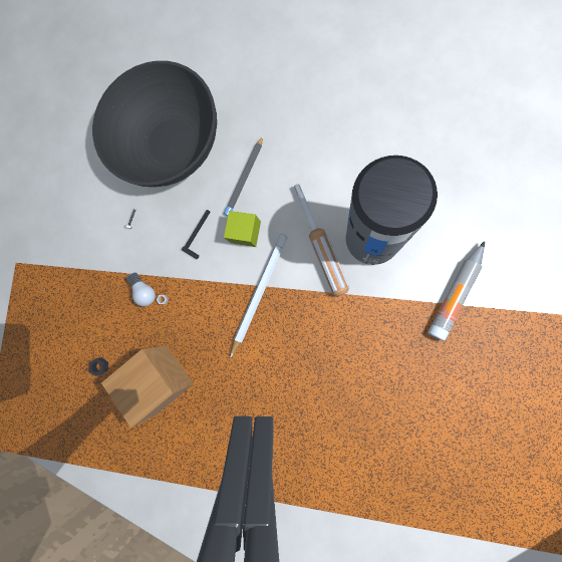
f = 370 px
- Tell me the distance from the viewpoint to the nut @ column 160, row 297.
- Its depth is about 38.5cm.
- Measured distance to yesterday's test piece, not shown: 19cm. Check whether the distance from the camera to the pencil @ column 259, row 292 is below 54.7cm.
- yes
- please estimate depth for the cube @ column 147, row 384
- Depth: 32.9cm.
